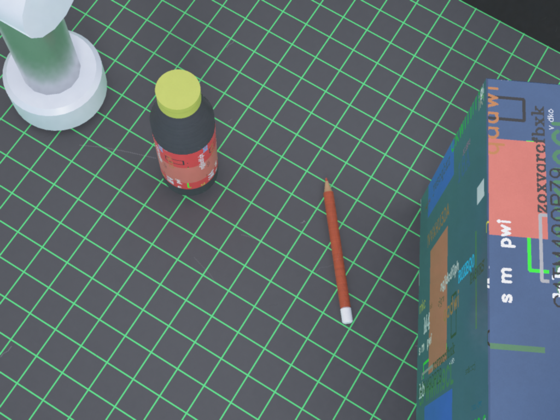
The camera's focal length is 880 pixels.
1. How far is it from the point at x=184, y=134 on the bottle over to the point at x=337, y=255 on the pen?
16.2 centimetres
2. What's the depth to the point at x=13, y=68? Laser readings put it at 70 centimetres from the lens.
70 centimetres
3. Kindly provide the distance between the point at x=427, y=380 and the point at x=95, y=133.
33.2 centimetres
